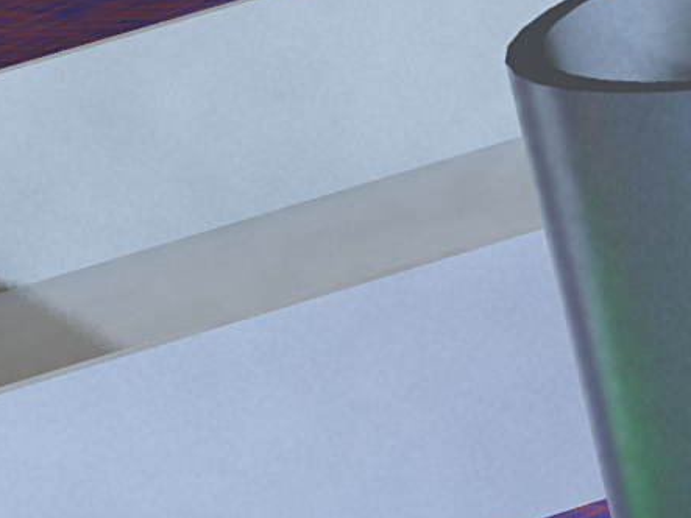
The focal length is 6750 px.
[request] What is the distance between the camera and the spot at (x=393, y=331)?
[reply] Roughly 774mm
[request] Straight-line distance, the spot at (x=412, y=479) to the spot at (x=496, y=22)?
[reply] Roughly 197mm
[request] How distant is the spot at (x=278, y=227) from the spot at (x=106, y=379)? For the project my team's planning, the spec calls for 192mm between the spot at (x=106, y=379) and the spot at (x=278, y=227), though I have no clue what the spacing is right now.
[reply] Roughly 185mm
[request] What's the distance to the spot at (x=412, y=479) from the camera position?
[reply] Roughly 777mm
